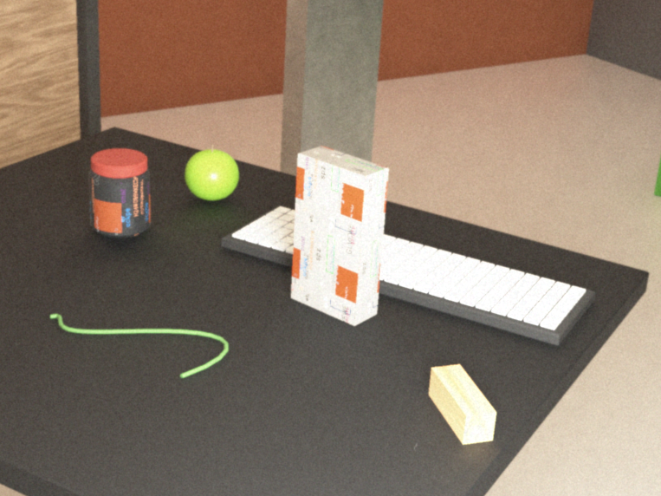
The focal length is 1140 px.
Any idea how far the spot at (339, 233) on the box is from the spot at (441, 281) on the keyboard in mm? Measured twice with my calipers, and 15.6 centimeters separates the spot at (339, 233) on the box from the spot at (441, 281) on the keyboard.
156 mm

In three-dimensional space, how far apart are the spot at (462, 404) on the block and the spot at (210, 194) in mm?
roughly 556 mm

